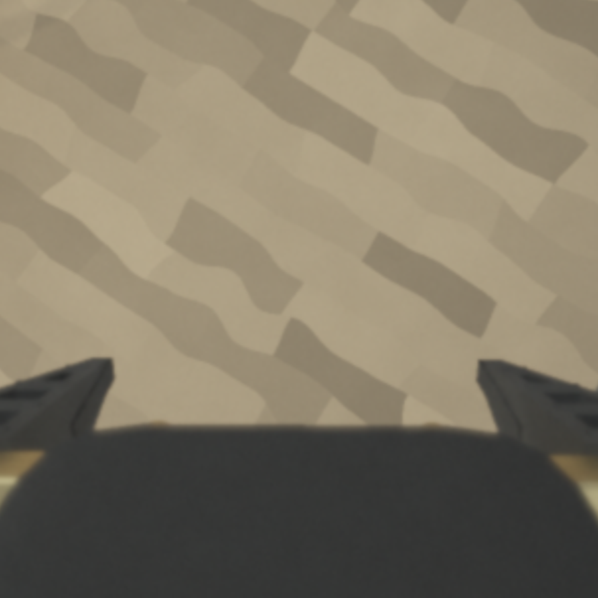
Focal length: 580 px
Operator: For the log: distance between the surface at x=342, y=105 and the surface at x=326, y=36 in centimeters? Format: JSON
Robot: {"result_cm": 3}
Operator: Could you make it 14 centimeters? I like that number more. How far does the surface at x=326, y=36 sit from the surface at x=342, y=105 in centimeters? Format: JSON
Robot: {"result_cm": 3}
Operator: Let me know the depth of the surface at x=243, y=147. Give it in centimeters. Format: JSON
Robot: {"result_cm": 27}
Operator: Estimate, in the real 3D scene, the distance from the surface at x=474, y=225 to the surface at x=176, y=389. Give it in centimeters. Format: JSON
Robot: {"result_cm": 16}
